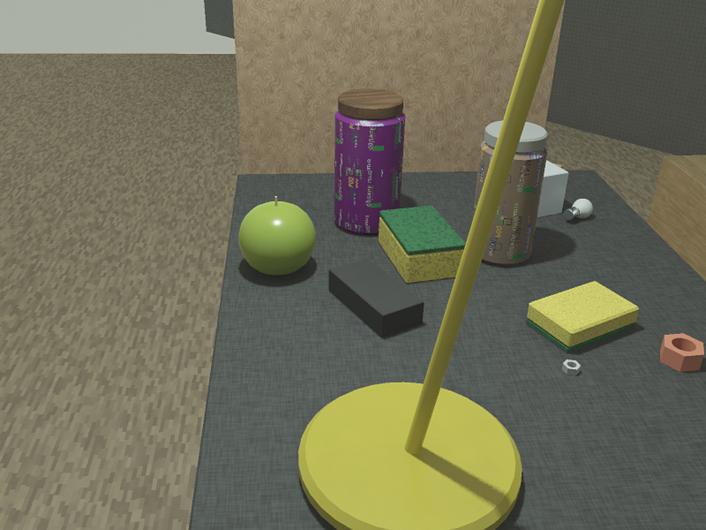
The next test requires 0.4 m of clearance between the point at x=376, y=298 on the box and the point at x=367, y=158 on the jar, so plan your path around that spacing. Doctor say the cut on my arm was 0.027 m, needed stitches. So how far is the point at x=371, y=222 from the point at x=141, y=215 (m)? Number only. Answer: 2.089
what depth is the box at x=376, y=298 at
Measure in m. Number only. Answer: 0.669
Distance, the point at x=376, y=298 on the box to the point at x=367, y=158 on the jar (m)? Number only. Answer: 0.188
